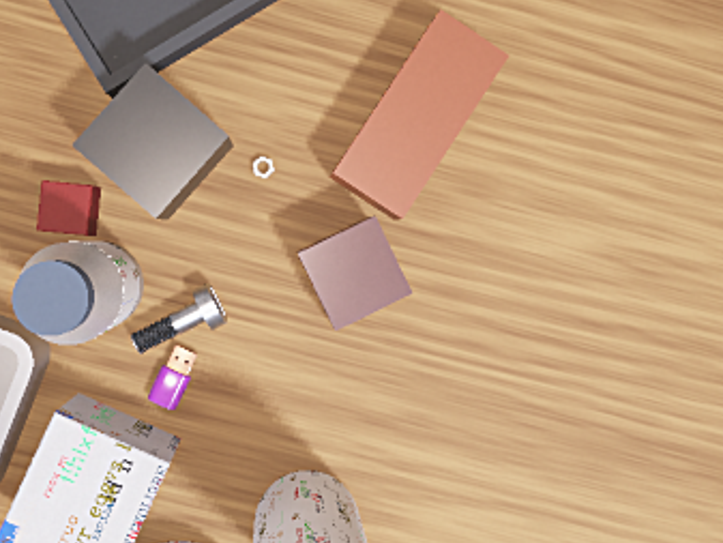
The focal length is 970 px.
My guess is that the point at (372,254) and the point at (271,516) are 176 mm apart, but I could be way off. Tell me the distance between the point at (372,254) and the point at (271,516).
128 mm

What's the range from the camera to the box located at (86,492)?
439 mm

